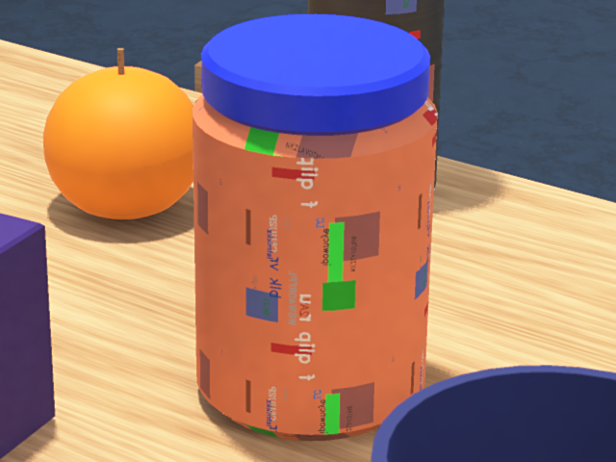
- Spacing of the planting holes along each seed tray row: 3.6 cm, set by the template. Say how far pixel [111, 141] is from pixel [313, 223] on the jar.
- roughly 17.1 cm
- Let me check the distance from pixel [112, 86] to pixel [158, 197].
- roughly 4.6 cm
